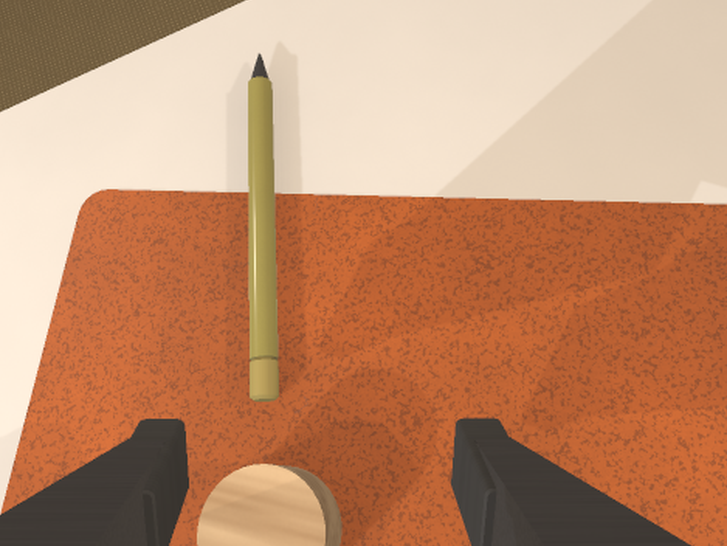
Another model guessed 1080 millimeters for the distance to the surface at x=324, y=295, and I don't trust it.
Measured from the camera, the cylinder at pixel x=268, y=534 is 149 millimeters away.
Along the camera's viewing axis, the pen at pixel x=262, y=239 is 189 millimeters out.
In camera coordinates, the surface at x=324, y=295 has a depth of 189 millimeters.
